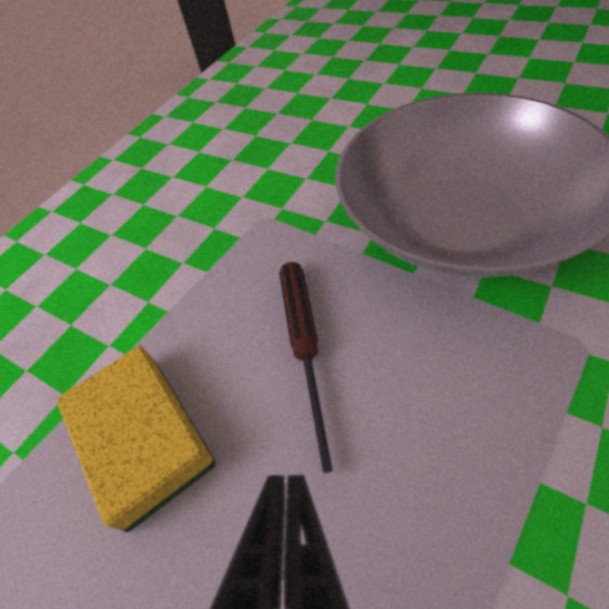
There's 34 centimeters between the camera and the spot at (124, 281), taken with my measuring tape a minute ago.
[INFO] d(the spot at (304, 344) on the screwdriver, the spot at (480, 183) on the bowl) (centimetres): 20.3
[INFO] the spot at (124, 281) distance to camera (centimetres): 34
